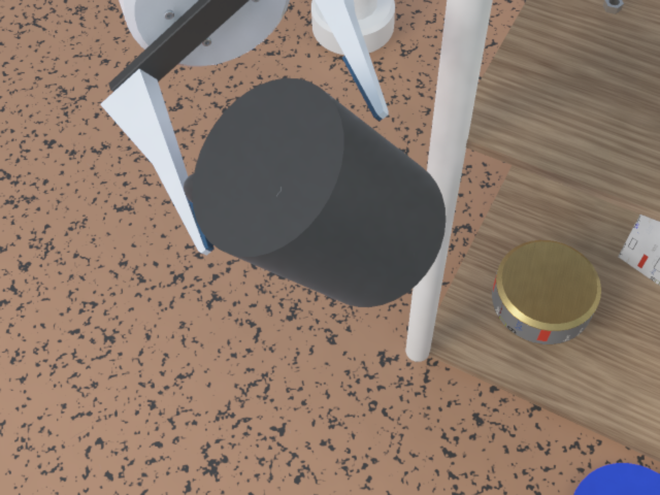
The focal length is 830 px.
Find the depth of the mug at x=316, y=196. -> 0.278 metres
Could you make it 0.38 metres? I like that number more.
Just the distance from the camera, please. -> 0.278 metres
